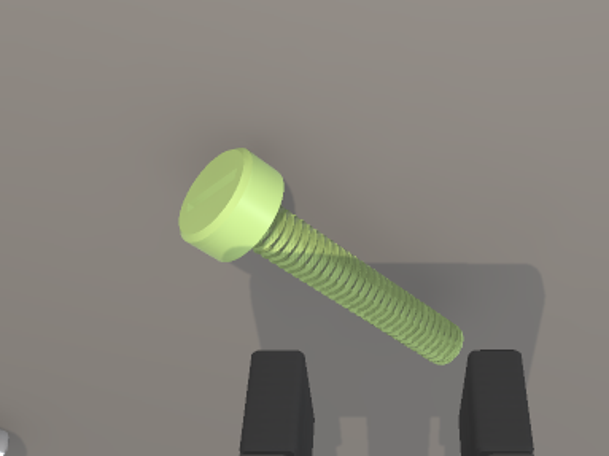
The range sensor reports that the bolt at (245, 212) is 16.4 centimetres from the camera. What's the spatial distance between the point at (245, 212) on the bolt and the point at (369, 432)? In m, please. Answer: 0.15 m
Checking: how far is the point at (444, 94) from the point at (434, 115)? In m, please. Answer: 0.006 m
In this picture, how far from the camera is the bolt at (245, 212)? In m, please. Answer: 0.164 m
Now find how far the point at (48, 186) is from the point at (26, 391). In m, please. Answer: 0.108 m
